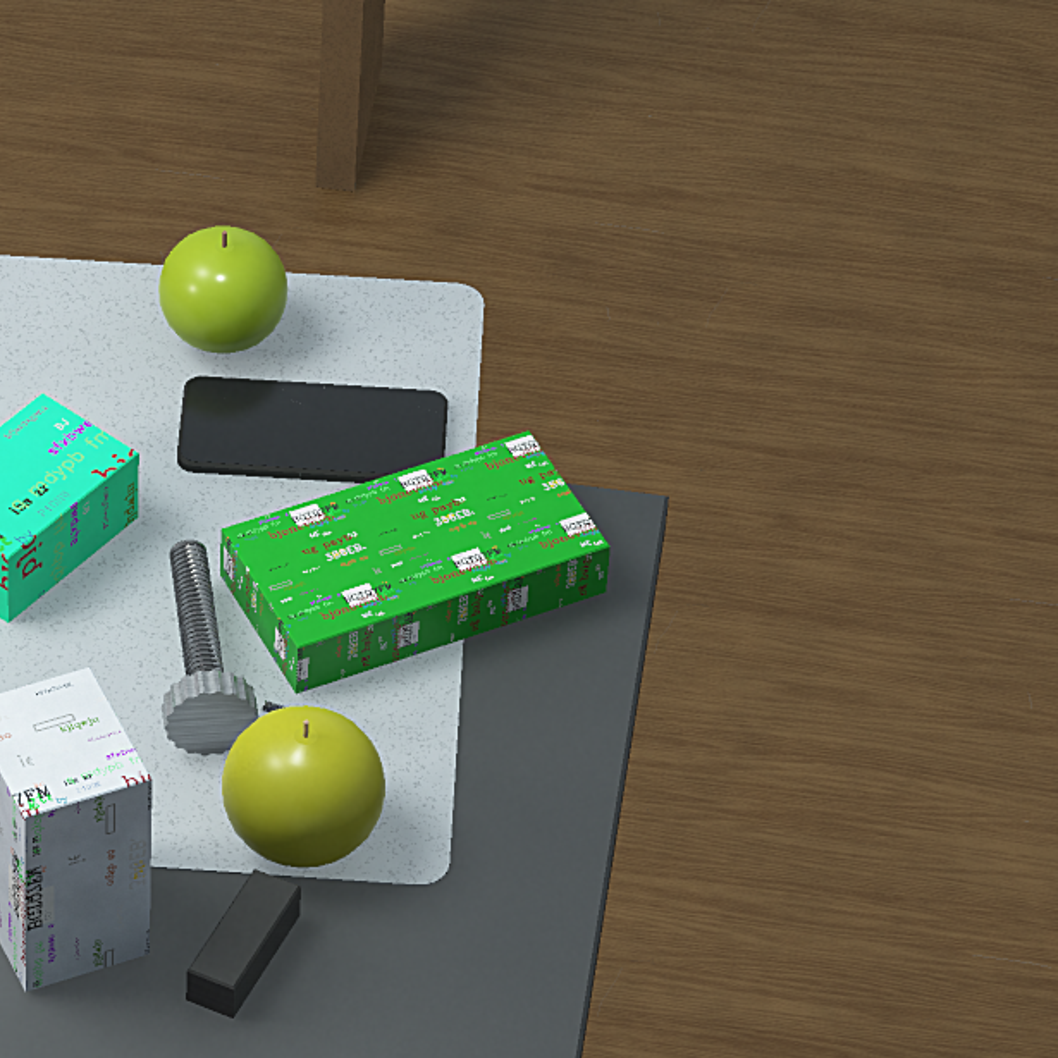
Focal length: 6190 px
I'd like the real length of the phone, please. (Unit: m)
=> About 0.14 m
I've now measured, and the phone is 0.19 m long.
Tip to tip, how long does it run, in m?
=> 0.19 m
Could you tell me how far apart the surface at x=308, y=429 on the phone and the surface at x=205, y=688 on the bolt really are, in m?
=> About 0.32 m
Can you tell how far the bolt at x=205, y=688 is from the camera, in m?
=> About 4.21 m
